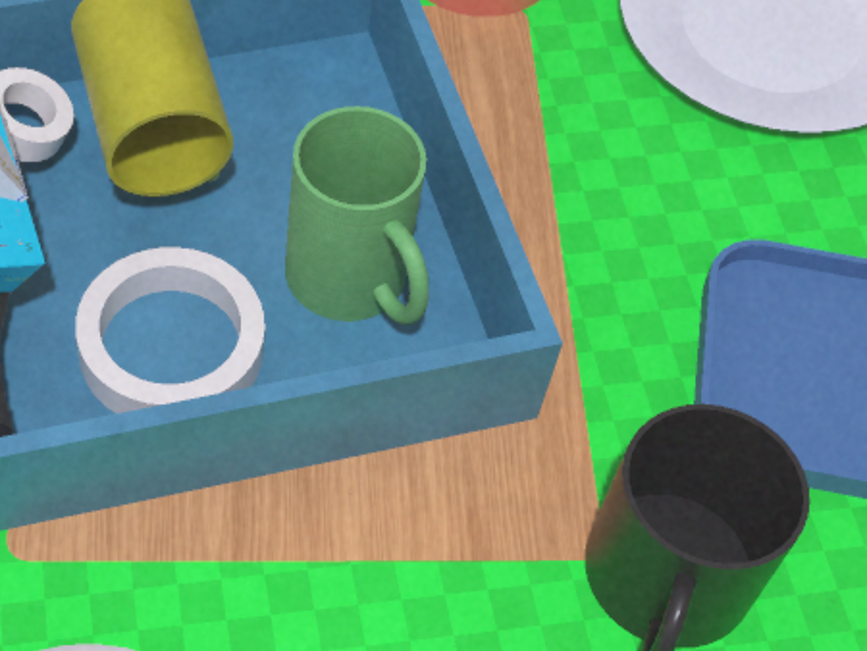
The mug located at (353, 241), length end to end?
4.7 inches.
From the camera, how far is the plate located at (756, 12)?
41.7 inches.
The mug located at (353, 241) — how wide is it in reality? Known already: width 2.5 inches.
2.5 inches.
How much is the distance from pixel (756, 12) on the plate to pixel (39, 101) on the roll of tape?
17.5 inches.
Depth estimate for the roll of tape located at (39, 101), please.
36.2 inches.
